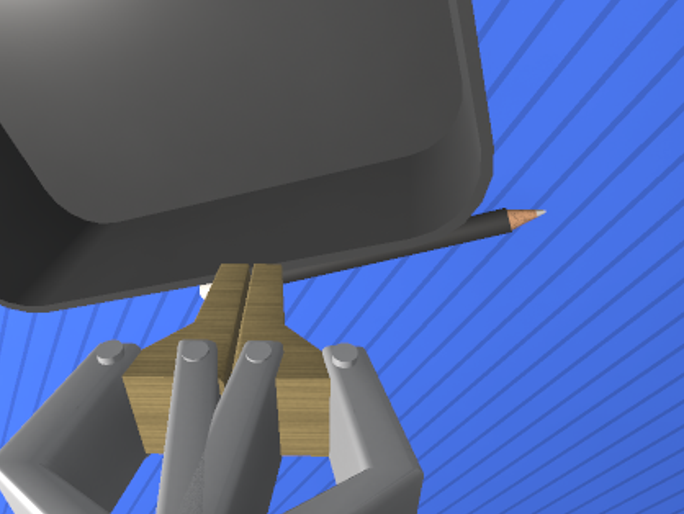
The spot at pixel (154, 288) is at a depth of 6.6 inches.
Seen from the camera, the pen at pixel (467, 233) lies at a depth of 7.9 inches.
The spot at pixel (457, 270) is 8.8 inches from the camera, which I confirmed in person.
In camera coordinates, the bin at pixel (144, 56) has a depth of 7 inches.
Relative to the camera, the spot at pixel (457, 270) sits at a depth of 8.8 inches.
